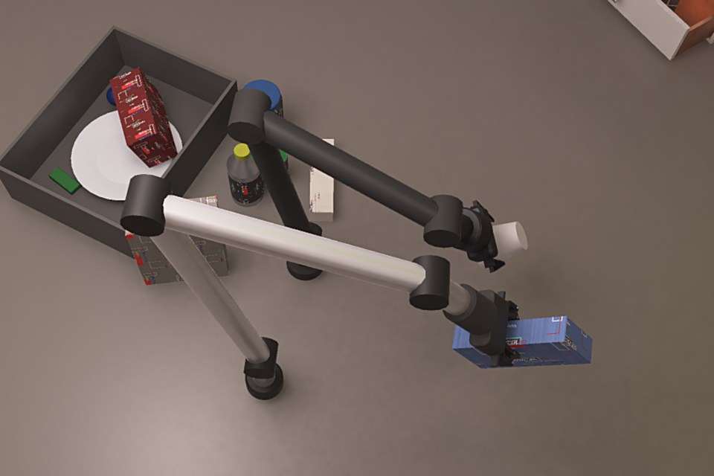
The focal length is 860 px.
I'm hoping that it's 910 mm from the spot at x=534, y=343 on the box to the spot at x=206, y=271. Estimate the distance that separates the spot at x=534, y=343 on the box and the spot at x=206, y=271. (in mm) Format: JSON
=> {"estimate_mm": 482}
